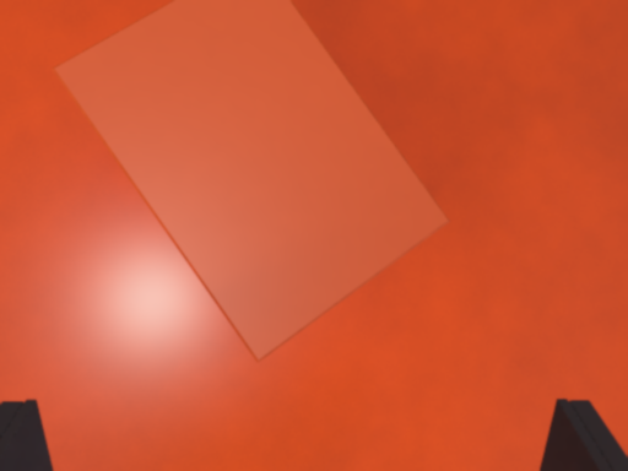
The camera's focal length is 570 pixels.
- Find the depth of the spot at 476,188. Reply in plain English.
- That's 0.259 meters.
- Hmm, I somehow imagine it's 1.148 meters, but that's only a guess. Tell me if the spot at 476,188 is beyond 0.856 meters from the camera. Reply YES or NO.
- NO
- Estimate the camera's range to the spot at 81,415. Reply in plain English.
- The depth is 0.221 meters.
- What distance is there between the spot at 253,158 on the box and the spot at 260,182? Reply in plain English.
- Around 0.008 meters.
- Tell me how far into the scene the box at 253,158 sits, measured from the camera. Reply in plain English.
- Depth: 0.173 meters.
